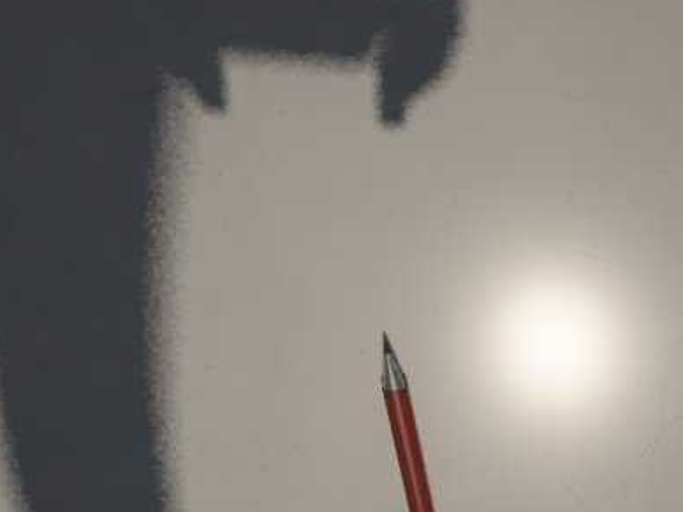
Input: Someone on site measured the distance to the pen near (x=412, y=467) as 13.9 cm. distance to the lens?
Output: The answer is 13.9 cm.
